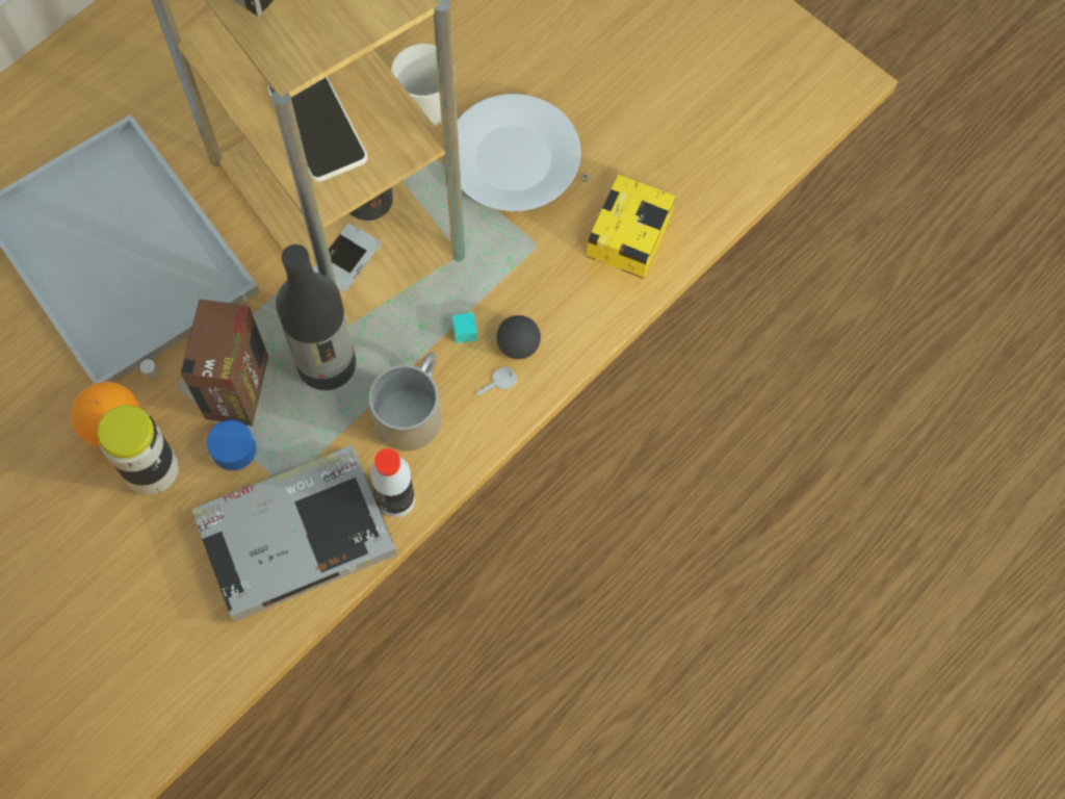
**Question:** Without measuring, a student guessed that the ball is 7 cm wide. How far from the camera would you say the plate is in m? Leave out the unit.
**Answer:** 2.02

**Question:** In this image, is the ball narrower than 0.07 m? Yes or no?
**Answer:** yes

